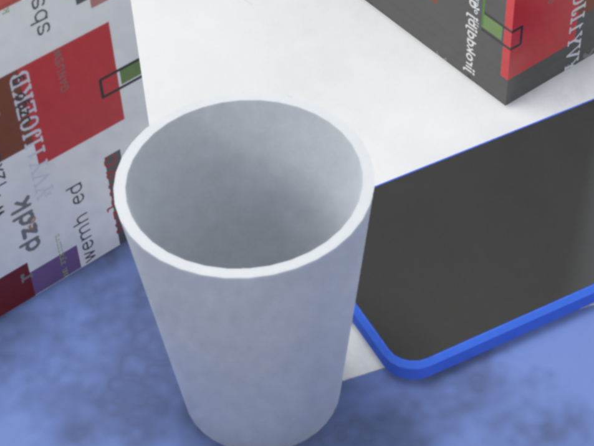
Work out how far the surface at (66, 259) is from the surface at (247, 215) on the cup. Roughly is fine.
0.08m
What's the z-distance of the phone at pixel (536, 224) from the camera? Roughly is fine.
0.48m
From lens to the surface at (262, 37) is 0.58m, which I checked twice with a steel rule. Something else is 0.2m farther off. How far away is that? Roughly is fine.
0.78m
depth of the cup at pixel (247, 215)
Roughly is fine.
0.45m
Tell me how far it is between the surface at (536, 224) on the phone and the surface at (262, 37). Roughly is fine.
0.14m
